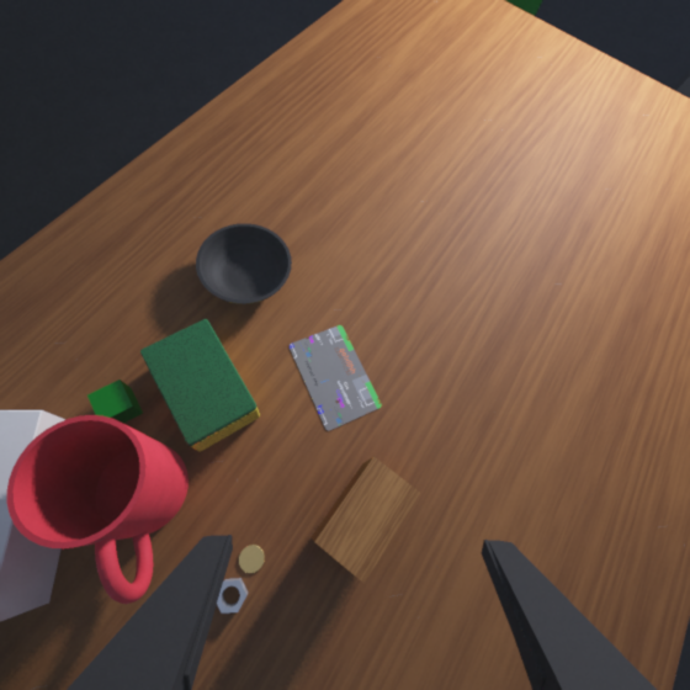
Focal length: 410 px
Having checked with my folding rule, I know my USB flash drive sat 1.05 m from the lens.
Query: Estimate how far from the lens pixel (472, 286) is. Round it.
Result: 0.42 m
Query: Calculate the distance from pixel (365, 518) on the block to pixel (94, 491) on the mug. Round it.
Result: 0.2 m
